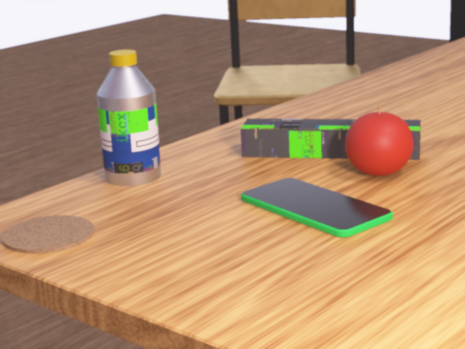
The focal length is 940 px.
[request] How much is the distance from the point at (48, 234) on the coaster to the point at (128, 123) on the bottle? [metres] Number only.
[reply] 0.178
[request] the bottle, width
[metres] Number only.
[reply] 0.064
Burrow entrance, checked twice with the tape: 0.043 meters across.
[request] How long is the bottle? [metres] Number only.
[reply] 0.153
